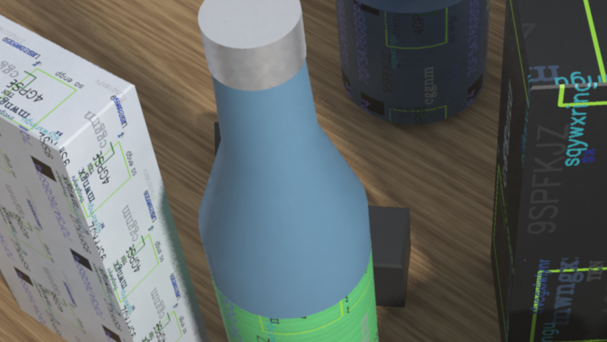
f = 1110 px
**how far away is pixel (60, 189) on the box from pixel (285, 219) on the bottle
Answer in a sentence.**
The distance is about 8.9 cm.

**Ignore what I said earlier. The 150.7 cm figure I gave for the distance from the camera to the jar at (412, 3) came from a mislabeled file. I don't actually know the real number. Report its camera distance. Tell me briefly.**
Depth: 53.1 cm.

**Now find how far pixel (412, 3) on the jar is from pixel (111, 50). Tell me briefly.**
Close to 20.9 cm.

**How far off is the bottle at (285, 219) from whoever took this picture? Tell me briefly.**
About 36.1 cm from the camera.

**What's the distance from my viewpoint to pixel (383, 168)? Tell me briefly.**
Approximately 58.1 cm.

